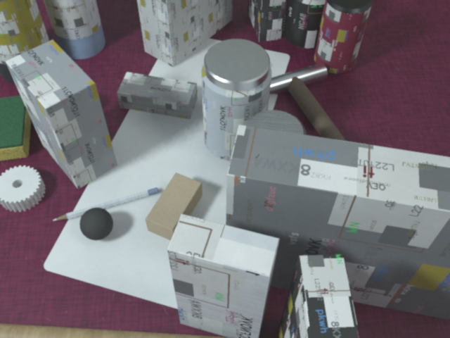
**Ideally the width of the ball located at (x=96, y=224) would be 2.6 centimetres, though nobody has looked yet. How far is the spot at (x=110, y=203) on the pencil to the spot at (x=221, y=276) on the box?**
approx 26.3 centimetres

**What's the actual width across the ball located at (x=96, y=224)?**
Maybe 3.8 centimetres.

